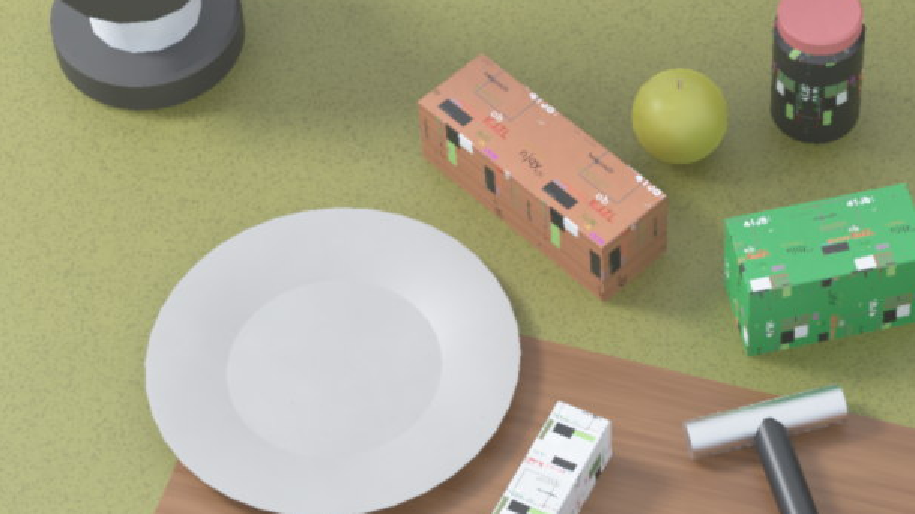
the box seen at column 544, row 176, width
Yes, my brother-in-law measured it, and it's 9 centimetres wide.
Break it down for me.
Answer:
Physical size: about 9.0 cm (as stated)
Answer: 9.0 cm
